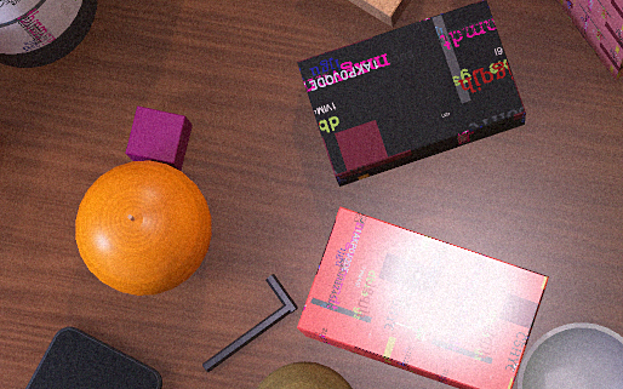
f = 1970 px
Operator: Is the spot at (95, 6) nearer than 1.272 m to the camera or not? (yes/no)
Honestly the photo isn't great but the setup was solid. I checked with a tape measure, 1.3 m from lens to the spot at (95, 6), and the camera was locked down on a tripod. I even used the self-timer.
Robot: no
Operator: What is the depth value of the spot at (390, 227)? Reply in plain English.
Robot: 1.202 m from the camera.
